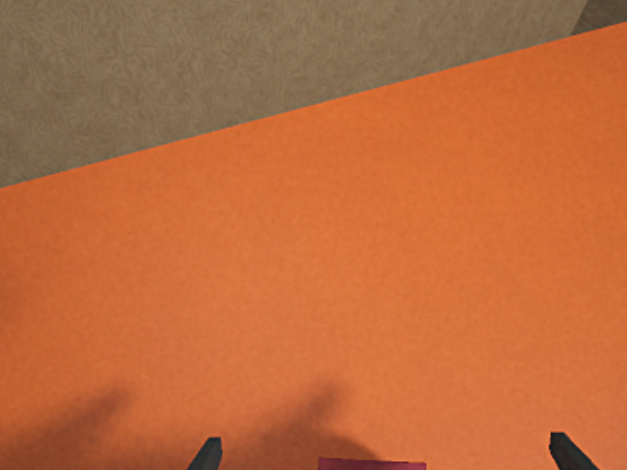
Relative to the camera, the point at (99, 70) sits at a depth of 52.3 cm.
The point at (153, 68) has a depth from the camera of 54.5 cm.
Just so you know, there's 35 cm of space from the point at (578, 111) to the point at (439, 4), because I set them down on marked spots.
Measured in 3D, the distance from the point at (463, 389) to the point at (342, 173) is 17.2 cm.
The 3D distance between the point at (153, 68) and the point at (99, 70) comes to 5.6 cm.
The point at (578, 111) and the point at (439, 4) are 35 cm apart.
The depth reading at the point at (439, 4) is 63.9 cm.
